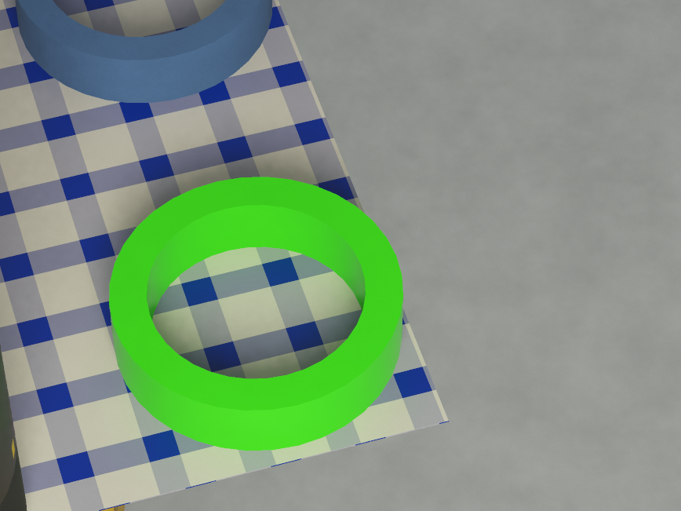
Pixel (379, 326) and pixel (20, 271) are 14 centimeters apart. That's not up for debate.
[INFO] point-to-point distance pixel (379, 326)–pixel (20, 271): 14 centimeters.
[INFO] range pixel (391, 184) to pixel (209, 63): 119.7 centimeters.
